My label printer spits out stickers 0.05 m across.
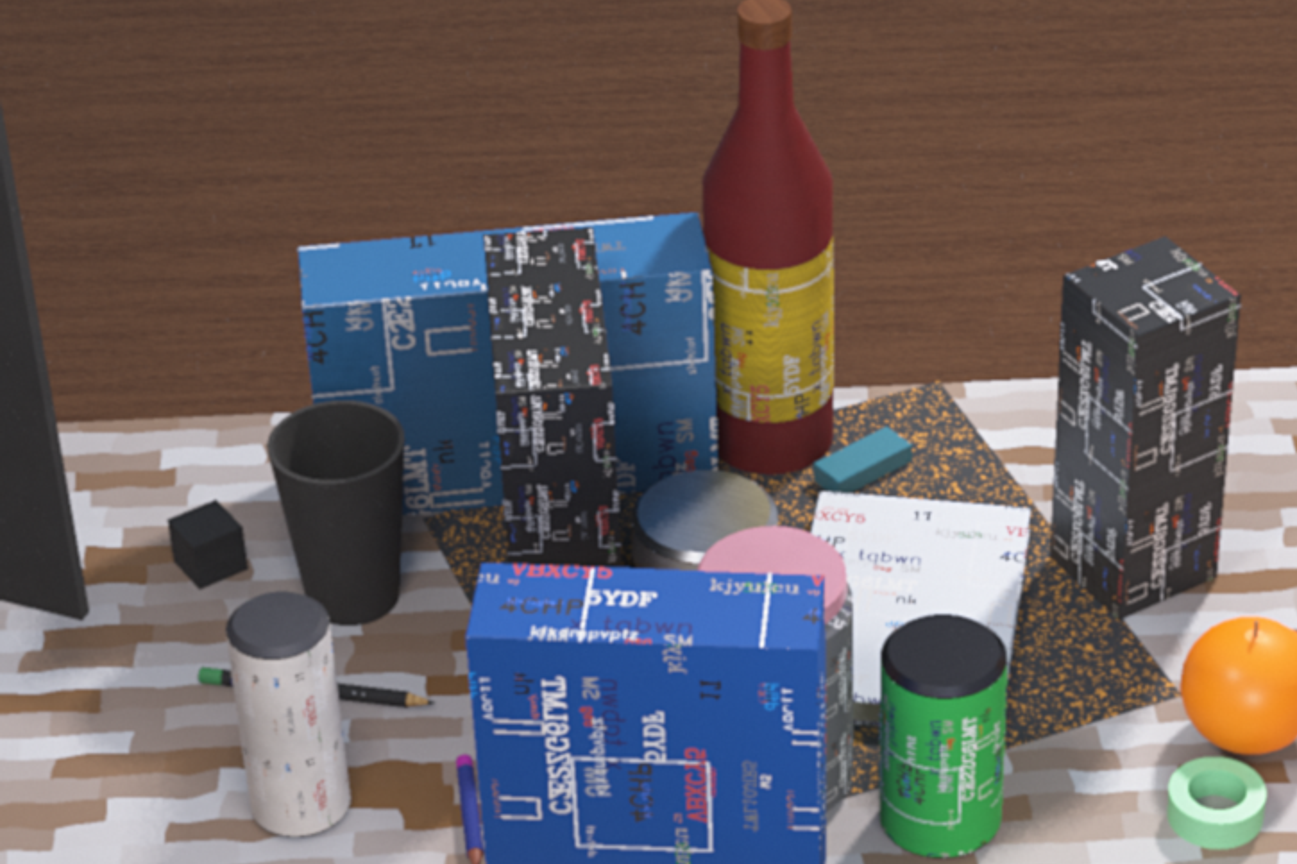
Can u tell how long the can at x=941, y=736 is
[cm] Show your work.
Distance ~ 186.6 cm
Opposite edges: (940, 857), (944, 614)
Apparent span = sqrt((944 - 940)**2 + (857 - 614)**2) = 243 px
Focal length ~ 3550 px
Actual span = distance * apparent span / focal length = 186.6 * 243 / 3550 = 12.8 cm
